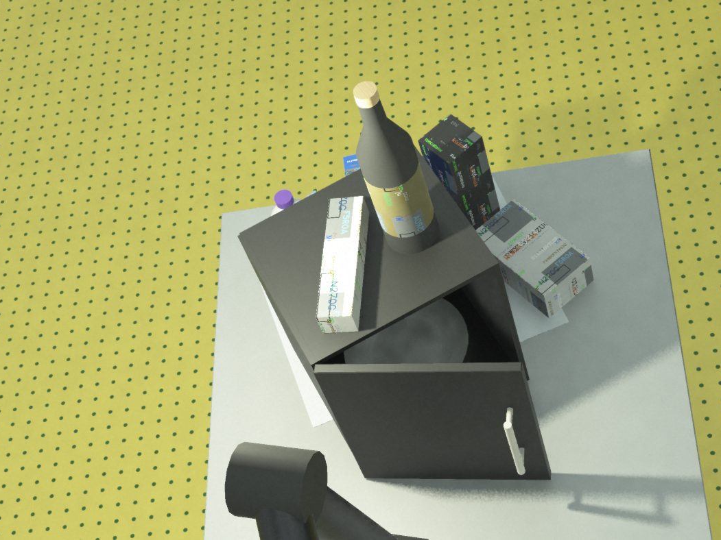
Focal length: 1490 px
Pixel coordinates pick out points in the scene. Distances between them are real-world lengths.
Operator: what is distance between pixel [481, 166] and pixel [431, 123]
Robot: About 112 centimetres.
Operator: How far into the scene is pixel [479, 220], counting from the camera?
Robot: About 244 centimetres.
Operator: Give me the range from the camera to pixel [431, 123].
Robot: About 346 centimetres.
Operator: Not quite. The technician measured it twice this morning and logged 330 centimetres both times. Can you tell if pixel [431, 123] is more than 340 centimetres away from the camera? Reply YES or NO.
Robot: NO.
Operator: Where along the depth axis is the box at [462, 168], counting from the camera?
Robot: About 221 centimetres.
